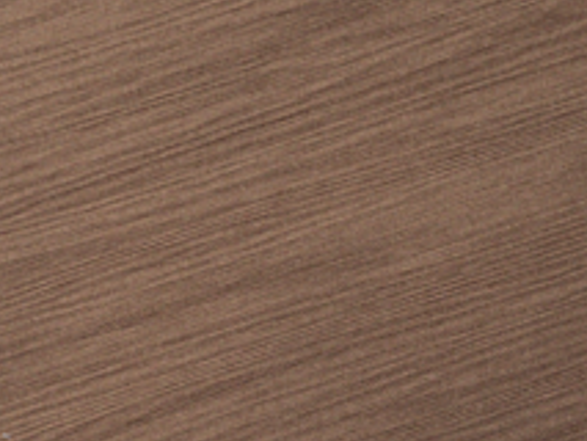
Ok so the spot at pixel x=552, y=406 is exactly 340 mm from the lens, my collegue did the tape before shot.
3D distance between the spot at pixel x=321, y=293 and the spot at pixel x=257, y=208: 31 mm
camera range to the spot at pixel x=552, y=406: 340 mm
